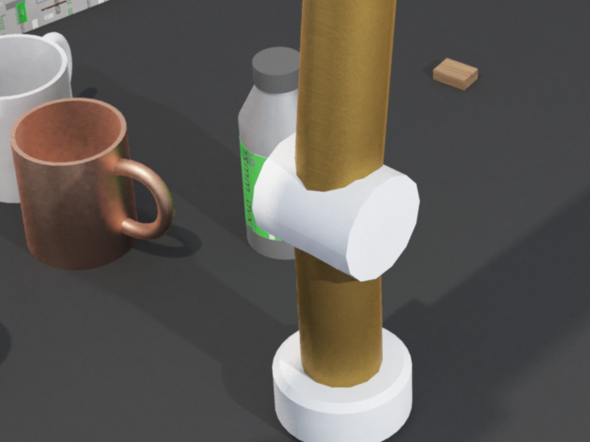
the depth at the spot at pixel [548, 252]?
About 117.4cm.
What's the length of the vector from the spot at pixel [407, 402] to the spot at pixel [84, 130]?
About 28.6cm.
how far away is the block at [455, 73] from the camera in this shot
About 131.4cm.
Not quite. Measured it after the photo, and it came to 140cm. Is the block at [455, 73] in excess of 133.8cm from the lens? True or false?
True.
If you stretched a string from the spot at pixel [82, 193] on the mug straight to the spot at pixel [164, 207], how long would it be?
About 5.3cm.
